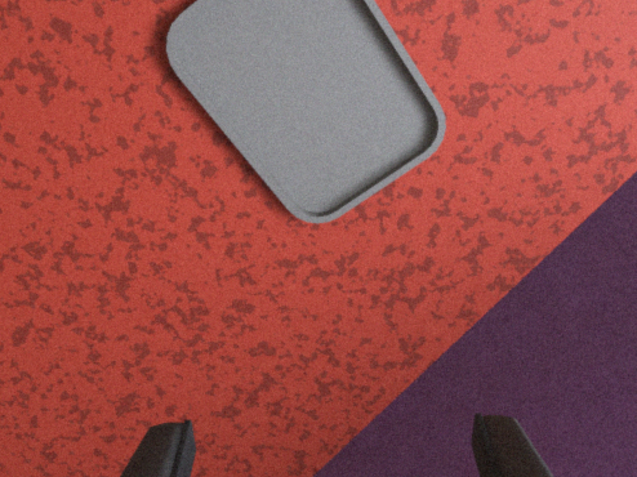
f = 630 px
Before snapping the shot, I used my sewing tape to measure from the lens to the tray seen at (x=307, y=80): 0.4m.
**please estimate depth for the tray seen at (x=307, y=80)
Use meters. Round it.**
That's 0.4m.

